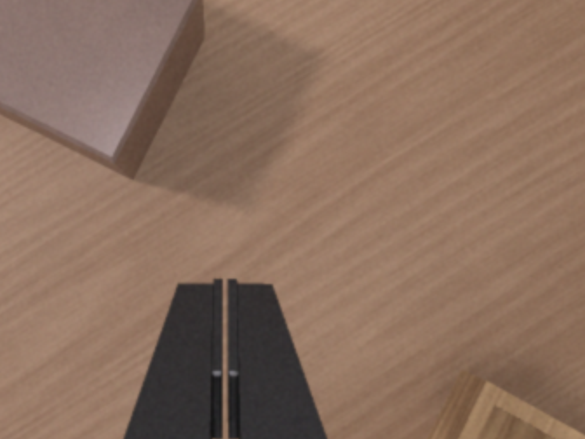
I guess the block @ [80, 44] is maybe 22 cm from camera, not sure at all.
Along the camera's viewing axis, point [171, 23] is 18 cm out.
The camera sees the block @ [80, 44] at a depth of 18 cm.
